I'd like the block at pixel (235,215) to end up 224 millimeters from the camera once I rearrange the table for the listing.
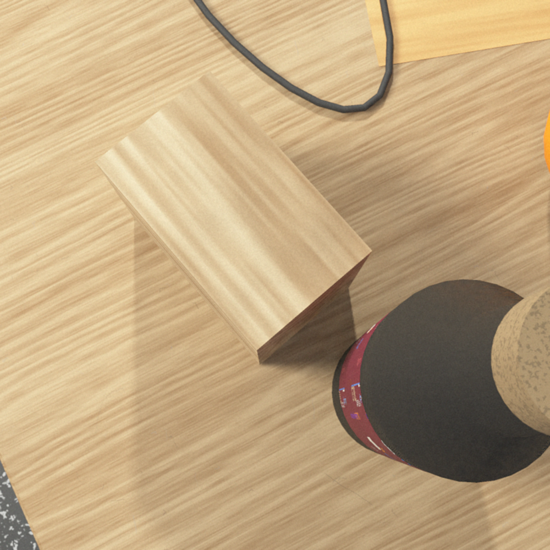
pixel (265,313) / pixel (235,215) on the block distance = 39 millimeters.
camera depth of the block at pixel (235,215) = 291 millimeters.
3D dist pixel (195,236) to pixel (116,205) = 105 millimeters.
